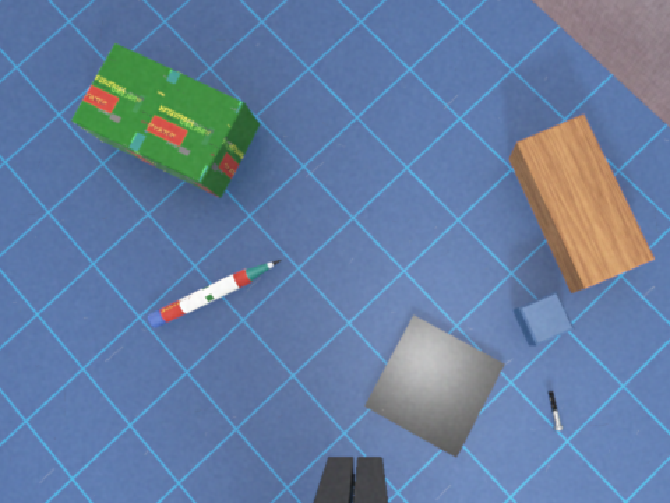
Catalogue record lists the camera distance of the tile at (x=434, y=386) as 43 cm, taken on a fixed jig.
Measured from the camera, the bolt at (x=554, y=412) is 40.9 cm away.
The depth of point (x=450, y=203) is 46.1 cm.
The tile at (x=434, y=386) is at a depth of 43 cm.
